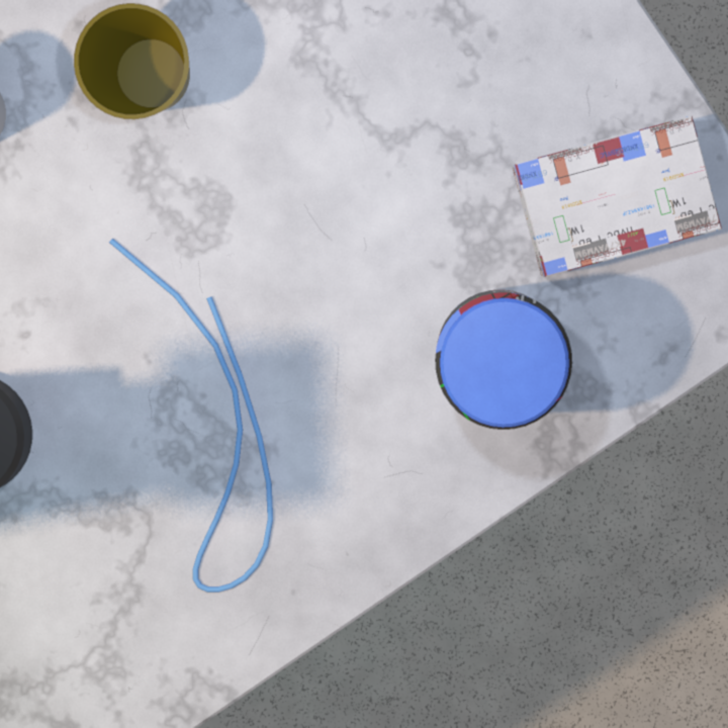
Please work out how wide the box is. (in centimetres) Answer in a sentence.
I'd say 7.4 cm.
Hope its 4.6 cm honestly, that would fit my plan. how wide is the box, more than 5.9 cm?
Yes
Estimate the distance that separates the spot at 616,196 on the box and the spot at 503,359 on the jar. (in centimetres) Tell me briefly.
Approximately 14.2 cm.
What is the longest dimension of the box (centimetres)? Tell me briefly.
11.9 cm.
